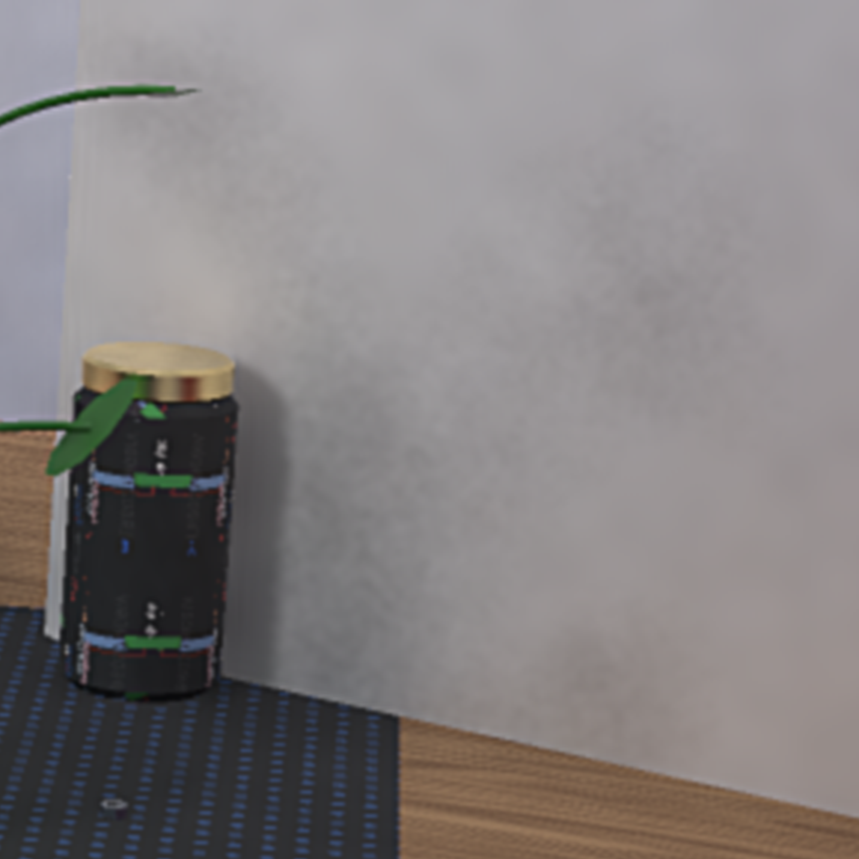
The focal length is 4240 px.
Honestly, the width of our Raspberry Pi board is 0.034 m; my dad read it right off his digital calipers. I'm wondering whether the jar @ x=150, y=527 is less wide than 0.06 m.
no
